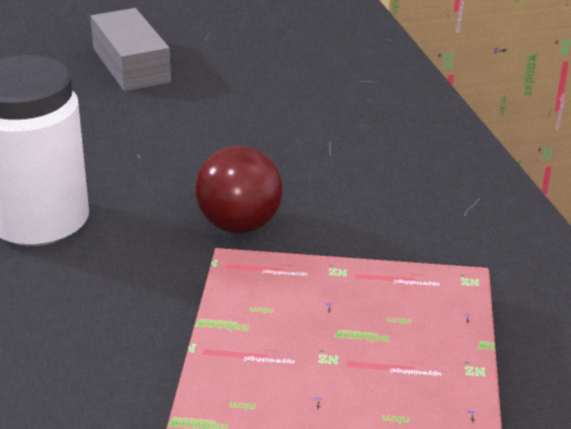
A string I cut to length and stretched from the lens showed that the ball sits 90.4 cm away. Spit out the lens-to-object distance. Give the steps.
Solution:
Depth ≈ 90.4 cm (your figure)
No estimate is needed, so the answer is 90.4 cm.
